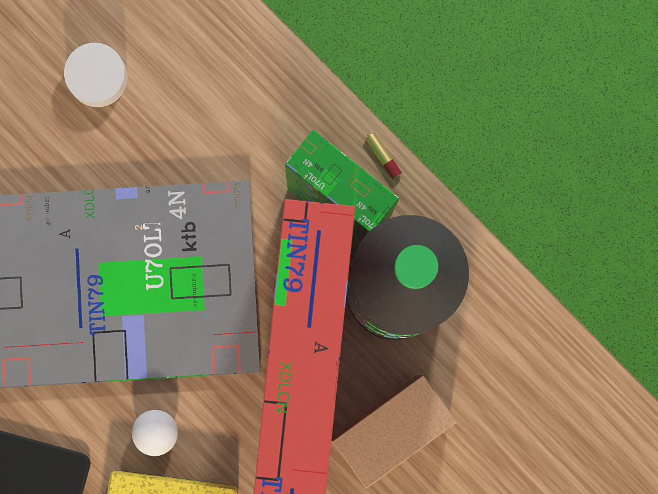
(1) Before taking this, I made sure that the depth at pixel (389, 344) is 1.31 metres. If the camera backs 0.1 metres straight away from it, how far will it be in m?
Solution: 1.41 metres
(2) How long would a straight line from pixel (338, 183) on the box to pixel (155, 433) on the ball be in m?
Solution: ~0.25 metres
